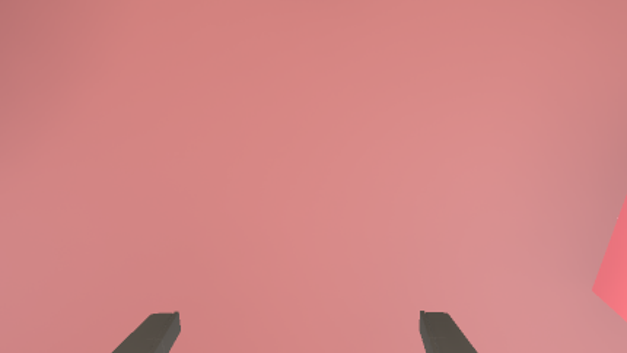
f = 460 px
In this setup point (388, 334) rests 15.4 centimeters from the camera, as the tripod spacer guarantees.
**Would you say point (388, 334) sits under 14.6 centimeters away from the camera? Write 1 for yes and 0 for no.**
0

